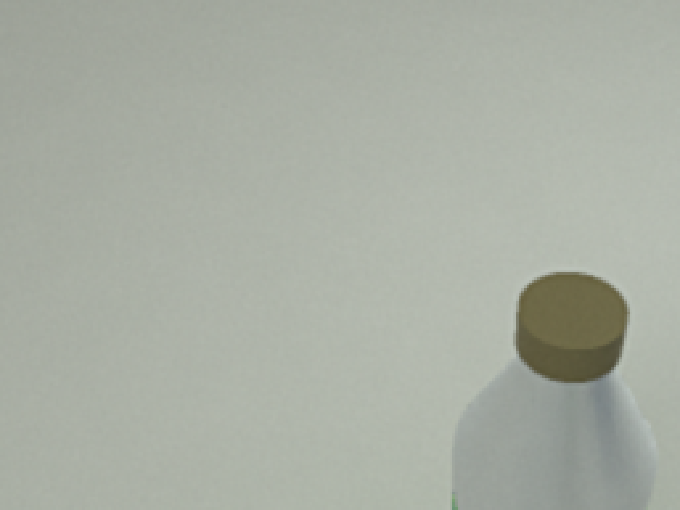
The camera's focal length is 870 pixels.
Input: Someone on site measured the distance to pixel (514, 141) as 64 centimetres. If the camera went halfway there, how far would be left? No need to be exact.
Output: 32 centimetres
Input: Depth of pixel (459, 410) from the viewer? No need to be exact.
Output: 45 centimetres
